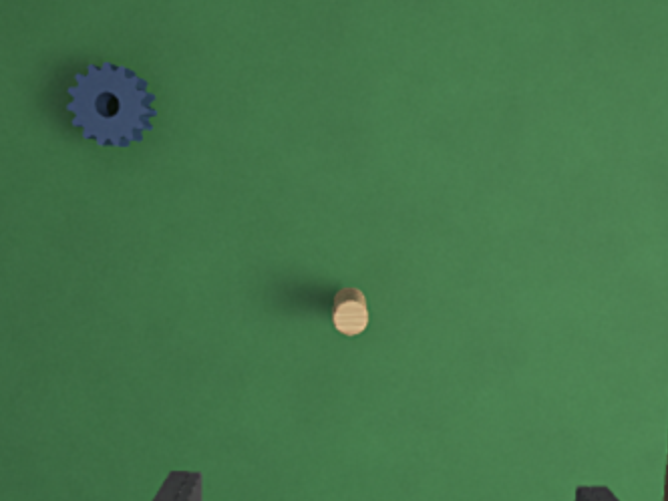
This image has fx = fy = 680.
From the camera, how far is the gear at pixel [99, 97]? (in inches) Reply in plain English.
About 15.4 inches.
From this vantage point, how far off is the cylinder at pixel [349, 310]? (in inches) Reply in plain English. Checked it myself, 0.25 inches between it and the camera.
I think there's been a mix-up: it looks like 14.8 inches, not 0.25 inches.
